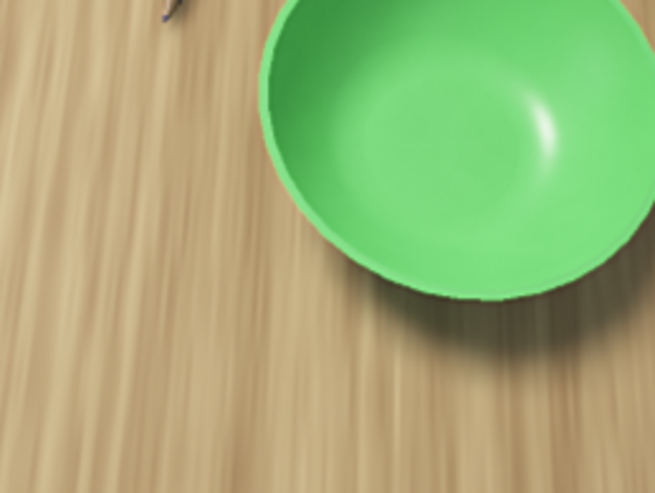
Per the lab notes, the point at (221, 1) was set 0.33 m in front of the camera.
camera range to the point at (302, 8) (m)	0.288
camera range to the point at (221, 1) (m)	0.33
